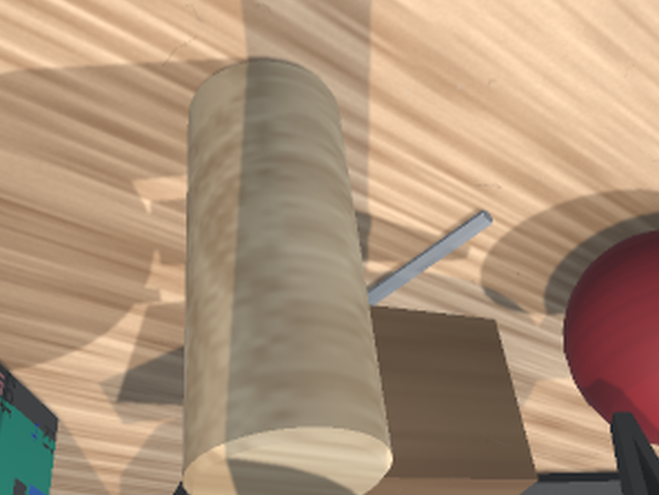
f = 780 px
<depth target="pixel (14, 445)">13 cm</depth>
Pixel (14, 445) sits 13 cm from the camera.
